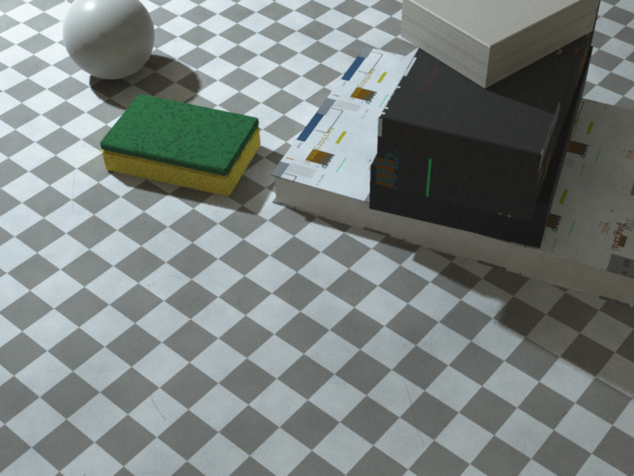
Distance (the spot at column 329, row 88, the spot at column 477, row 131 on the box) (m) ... 0.236
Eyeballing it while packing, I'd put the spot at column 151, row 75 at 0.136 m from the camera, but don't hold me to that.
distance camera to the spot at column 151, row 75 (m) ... 0.735
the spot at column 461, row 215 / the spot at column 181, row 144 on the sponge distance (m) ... 0.195
